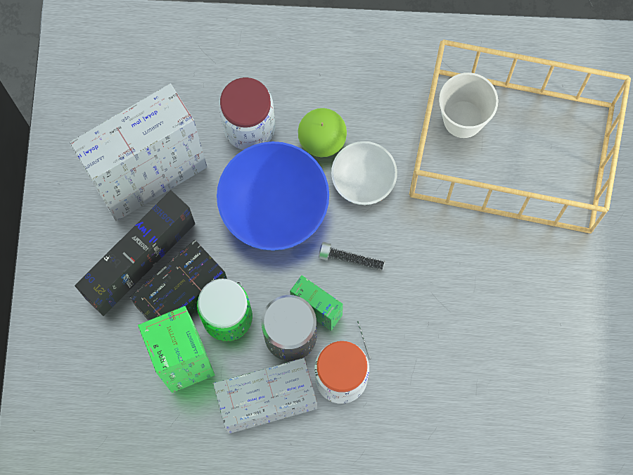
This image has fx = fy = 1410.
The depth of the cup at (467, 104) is 207 centimeters.
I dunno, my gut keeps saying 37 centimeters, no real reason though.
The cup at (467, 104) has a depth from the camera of 207 centimeters.
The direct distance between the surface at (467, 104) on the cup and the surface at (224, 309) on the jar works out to 49 centimeters.
